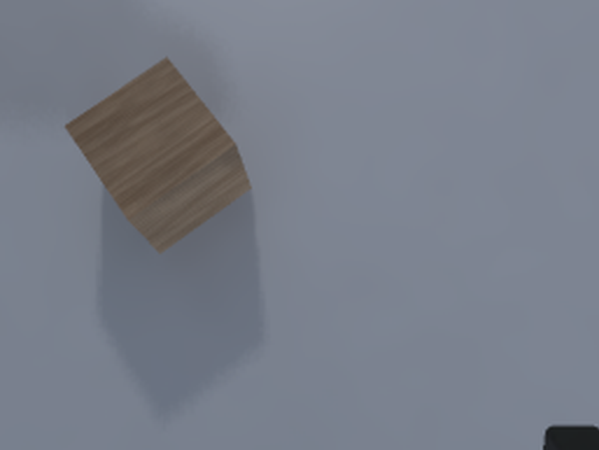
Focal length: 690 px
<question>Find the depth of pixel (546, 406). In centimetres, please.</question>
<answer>26.6</answer>
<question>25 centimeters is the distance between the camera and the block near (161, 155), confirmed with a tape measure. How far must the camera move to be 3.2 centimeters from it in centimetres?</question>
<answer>21.8</answer>
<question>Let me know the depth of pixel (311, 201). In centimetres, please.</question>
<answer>29.2</answer>
